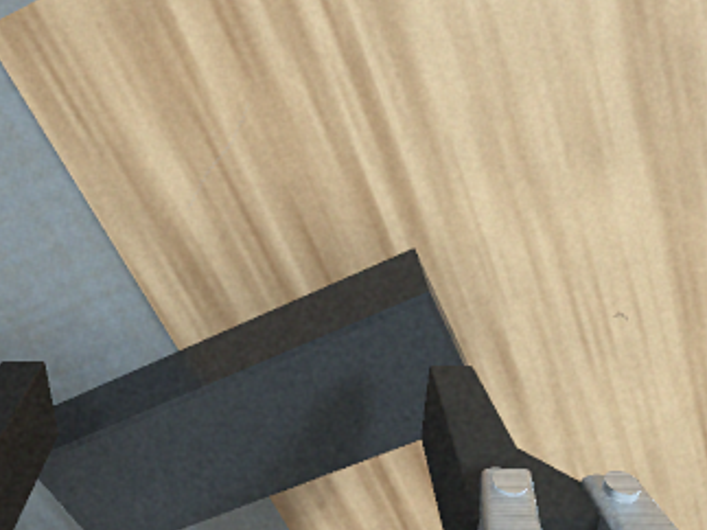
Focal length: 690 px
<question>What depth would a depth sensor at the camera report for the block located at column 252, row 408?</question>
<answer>About 6.3 in</answer>
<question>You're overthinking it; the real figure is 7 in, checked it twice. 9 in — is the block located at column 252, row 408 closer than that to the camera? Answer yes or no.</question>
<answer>Yes</answer>
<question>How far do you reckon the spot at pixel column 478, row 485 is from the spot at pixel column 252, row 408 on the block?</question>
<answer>About 3.3 in</answer>
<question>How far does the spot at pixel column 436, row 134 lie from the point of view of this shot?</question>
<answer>About 7 in</answer>
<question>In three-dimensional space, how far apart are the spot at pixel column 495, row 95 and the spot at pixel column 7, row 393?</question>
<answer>About 5.1 in</answer>
